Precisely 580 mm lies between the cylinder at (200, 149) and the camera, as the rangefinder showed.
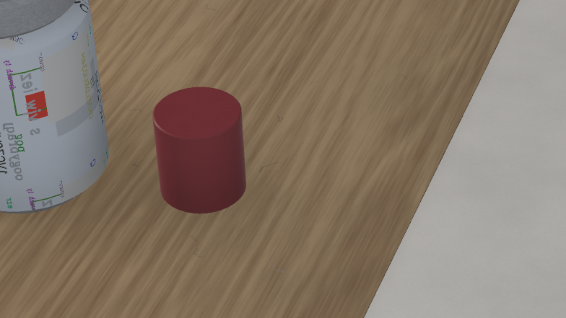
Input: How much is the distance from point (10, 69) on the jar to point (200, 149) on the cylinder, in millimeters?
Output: around 76 mm
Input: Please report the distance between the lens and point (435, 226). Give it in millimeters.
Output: around 590 mm
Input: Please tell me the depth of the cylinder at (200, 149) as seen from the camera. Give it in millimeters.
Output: 580 mm
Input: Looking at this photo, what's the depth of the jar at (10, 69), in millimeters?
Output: around 556 mm
